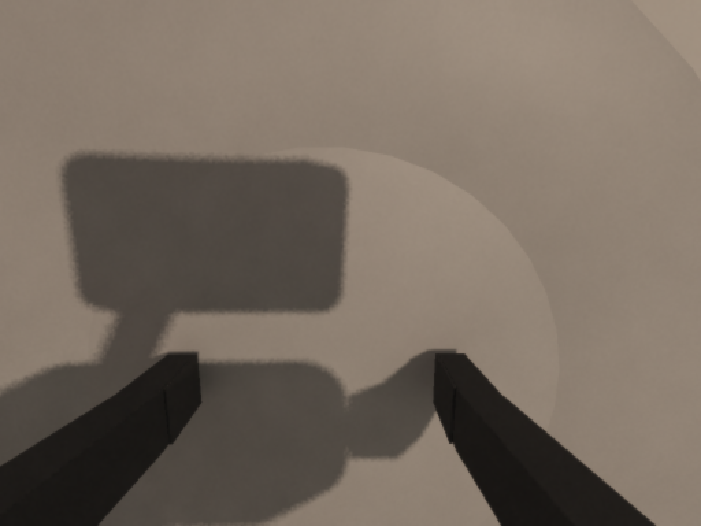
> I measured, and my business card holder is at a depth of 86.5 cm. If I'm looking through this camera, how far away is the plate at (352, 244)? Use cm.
10.6 cm
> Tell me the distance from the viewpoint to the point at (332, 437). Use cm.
11.9 cm
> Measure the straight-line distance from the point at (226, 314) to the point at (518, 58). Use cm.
10.6 cm
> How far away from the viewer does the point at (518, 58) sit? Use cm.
8.9 cm
